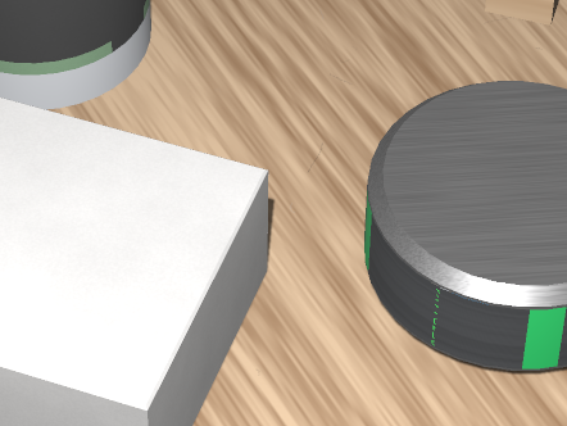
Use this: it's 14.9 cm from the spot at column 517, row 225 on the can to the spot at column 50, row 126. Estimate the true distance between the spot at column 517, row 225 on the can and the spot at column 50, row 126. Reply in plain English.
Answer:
Going straight from the spot at column 517, row 225 on the can to the spot at column 50, row 126 covers 14.9 cm.
